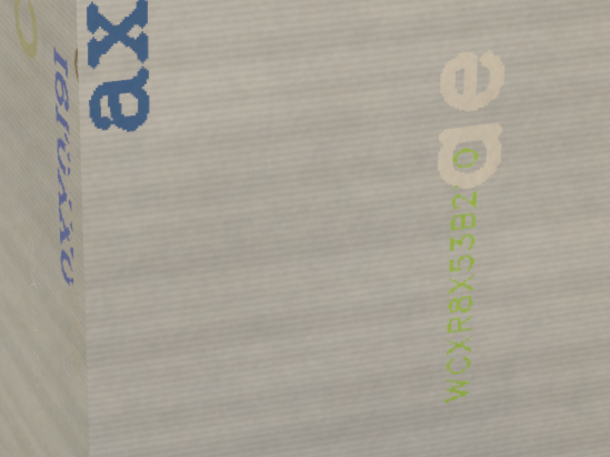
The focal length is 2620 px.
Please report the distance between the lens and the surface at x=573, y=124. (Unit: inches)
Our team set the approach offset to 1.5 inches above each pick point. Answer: 9.6
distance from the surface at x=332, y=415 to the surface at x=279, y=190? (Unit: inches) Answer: 1
